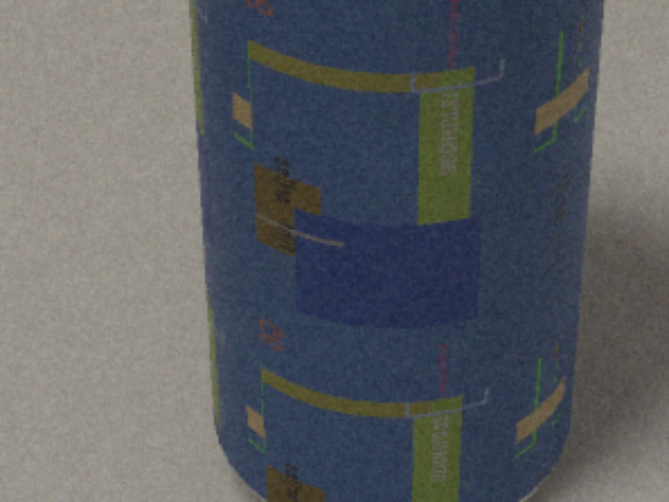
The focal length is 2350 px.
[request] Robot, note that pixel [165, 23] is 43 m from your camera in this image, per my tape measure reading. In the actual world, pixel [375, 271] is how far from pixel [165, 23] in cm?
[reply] 15 cm.
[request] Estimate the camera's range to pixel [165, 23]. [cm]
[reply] Roughly 43 cm. The 43 m figure must have the wrong number or unit.
